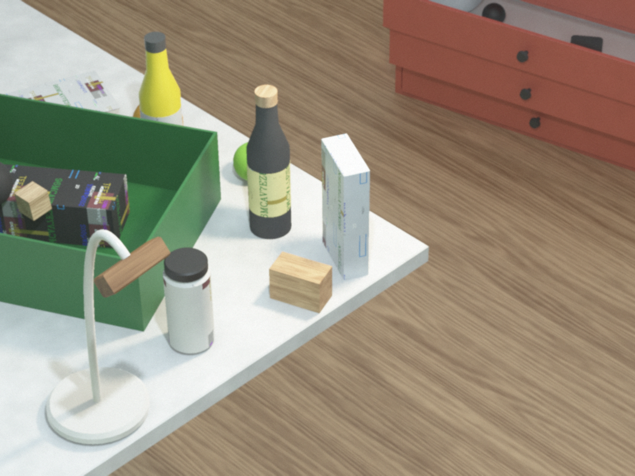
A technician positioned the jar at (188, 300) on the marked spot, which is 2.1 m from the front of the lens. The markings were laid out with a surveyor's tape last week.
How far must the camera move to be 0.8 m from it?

1.3 m

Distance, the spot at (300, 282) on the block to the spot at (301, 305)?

0.04 m

